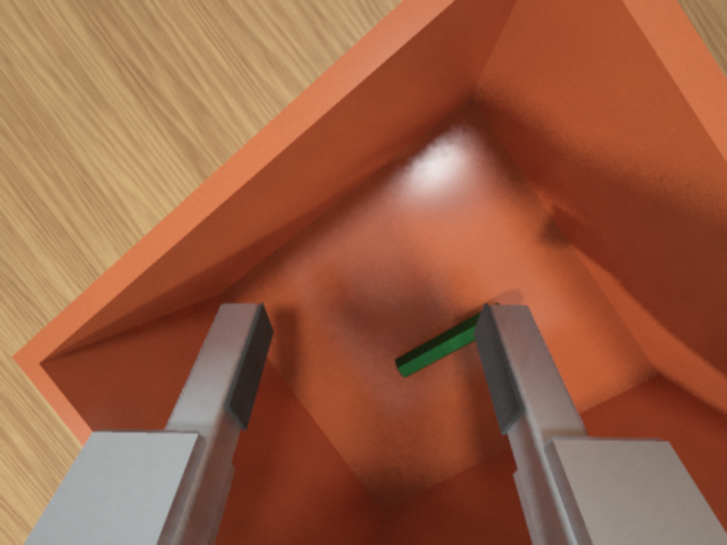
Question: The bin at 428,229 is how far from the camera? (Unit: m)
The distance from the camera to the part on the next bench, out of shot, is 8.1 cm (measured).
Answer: 0.132 meters

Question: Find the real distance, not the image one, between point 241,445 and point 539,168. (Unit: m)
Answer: 0.144 meters

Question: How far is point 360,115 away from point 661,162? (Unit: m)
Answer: 0.061 meters

